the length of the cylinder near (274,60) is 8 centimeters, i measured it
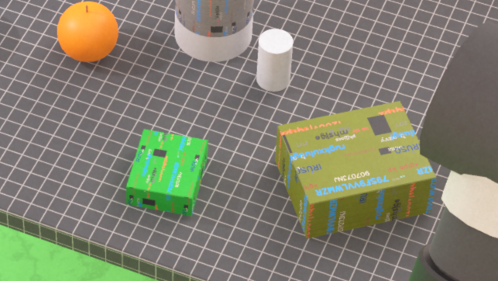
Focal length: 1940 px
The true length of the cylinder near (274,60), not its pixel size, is 8 centimeters.
